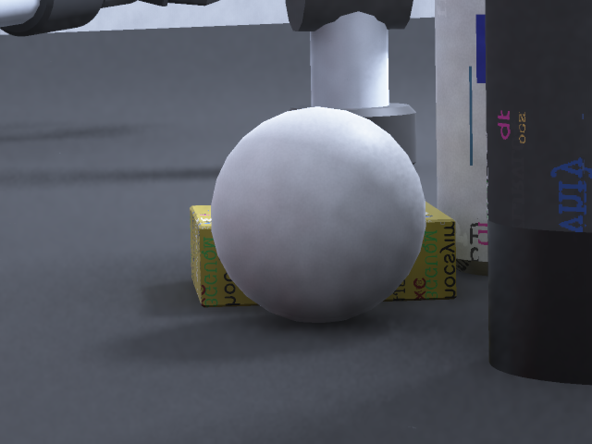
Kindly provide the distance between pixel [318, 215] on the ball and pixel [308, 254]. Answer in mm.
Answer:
~12 mm
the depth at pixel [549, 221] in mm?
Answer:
~586 mm
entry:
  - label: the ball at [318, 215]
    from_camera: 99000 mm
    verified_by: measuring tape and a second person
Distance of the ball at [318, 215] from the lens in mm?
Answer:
99000 mm can't be right. It looks like about 663 mm.
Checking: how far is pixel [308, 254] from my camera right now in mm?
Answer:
~665 mm
